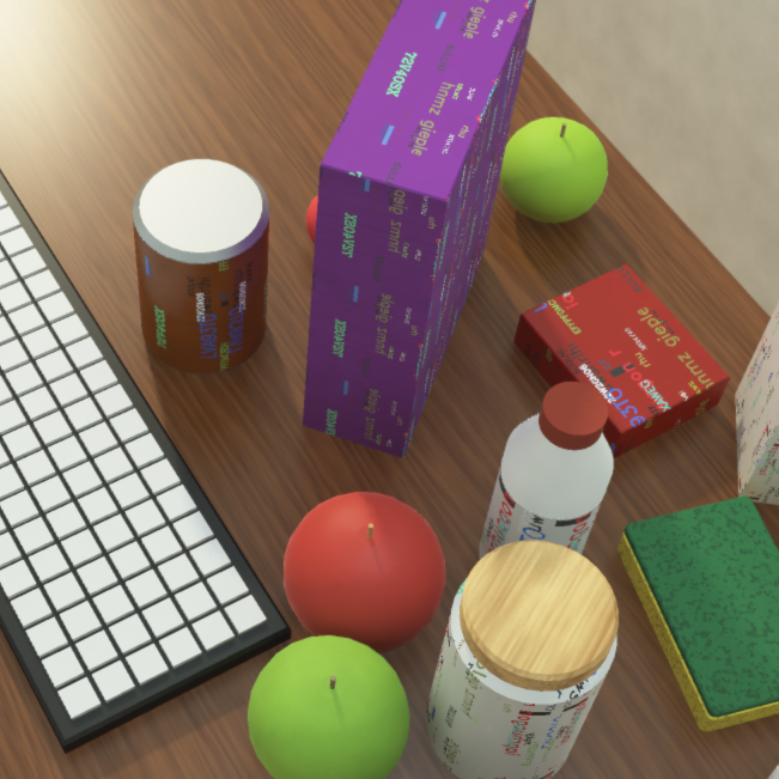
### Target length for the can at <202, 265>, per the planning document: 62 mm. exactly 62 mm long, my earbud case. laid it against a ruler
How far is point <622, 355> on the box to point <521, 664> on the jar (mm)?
277 mm

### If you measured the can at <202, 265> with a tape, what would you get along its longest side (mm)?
125 mm

